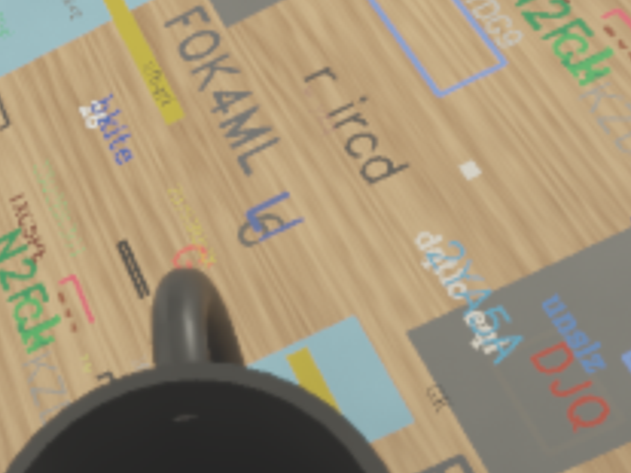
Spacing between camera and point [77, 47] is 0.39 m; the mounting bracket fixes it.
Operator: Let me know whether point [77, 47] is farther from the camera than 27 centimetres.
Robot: yes
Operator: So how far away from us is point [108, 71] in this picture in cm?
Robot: 38.2
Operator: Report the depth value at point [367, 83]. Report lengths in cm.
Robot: 36.3
